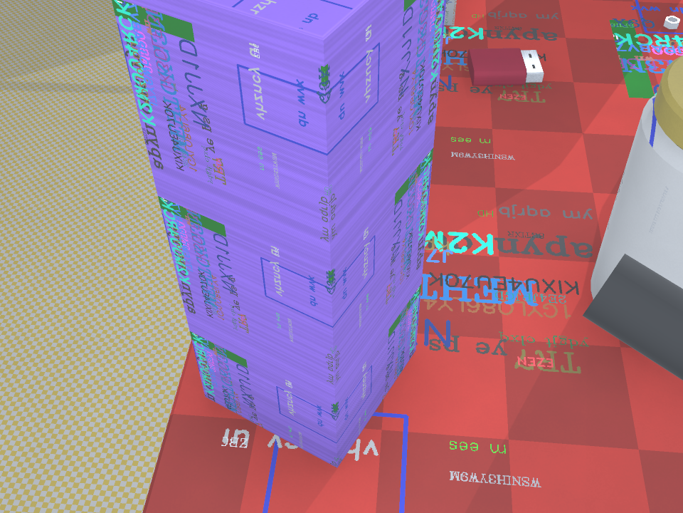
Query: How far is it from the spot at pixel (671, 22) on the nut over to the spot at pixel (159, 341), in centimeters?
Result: 100.7
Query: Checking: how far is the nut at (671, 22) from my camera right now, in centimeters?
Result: 58.3
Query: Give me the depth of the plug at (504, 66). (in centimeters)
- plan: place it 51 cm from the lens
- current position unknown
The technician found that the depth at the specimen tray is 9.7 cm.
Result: 53.5
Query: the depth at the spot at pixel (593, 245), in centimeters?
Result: 43.6
